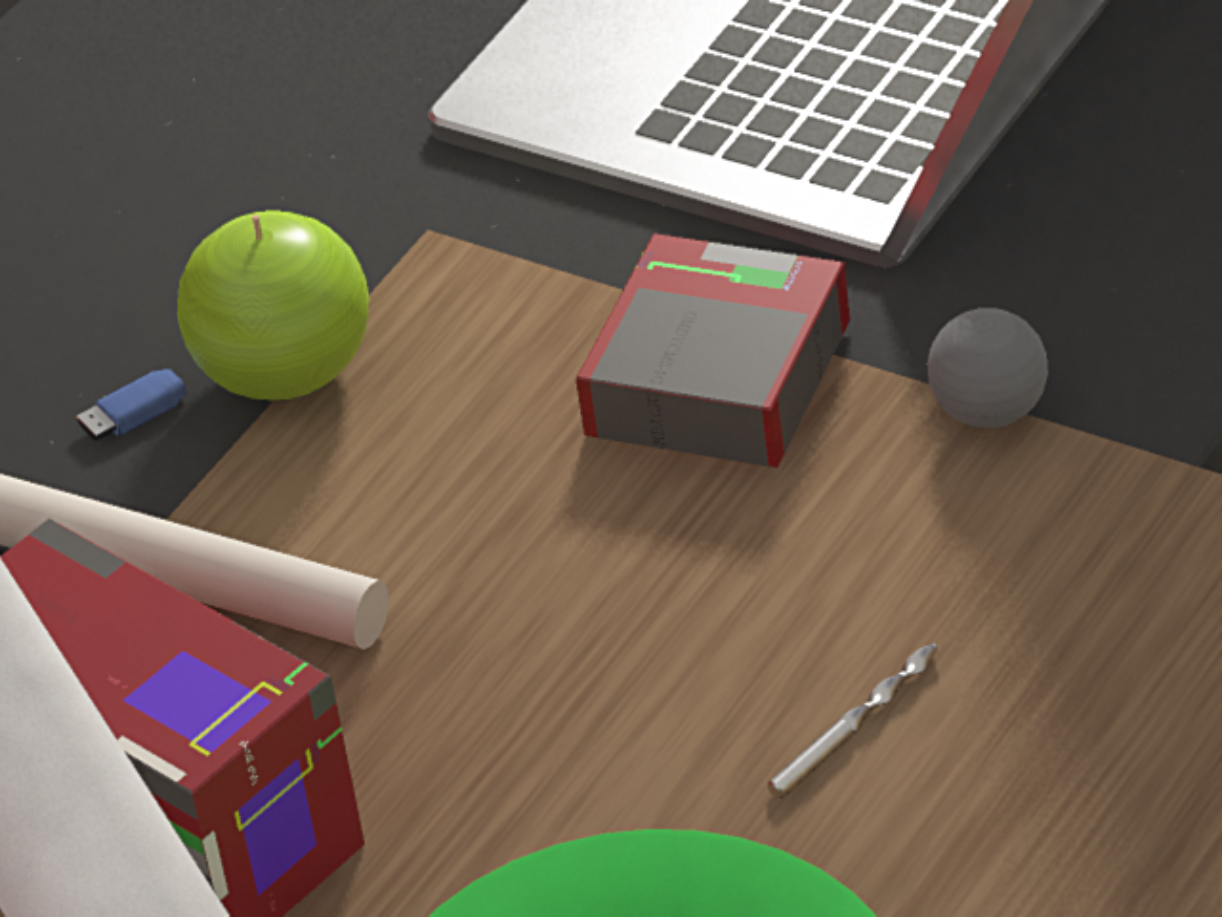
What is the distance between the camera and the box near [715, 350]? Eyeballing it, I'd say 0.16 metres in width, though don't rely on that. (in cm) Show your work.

True size ≈ 8.2 cm
Endpoints: (603, 330), (825, 367)
Size in the image = √((825 − 603)² + (367 − 330)²) = 225 px
Focal length ≈ 5310 px
Depth = focal length × true size / size in the image = 5310 × 8.2 / 225 = 193.5 cm
